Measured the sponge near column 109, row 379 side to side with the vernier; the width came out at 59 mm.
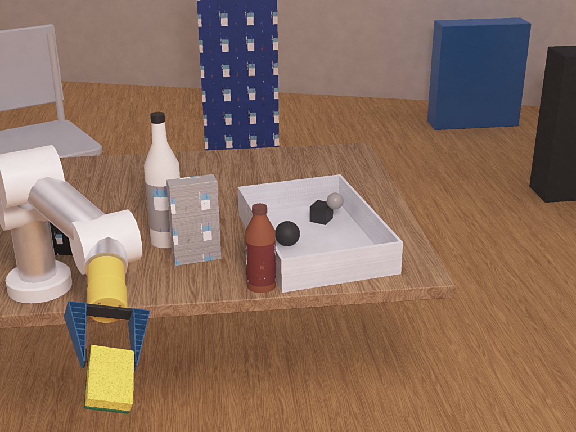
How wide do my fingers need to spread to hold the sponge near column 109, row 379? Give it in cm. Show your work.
True span ≈ 5.9 cm (your figure)
There's nothing to calculate: the width is 5.9 cm.
